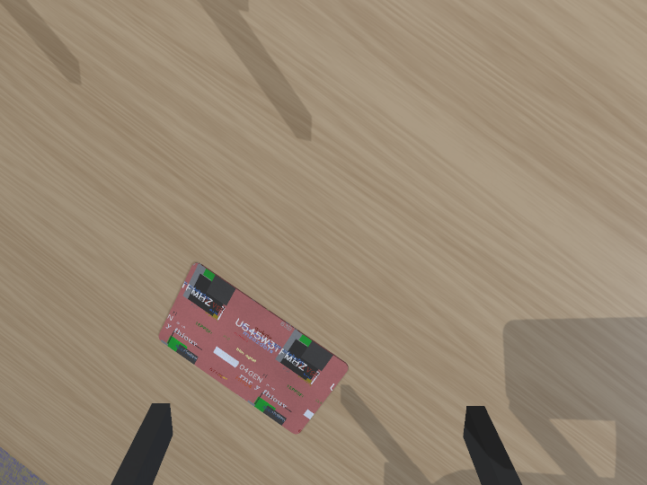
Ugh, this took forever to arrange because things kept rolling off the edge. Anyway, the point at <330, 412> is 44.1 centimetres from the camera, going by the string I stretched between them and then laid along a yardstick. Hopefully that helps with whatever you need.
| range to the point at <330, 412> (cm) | 44.1 |
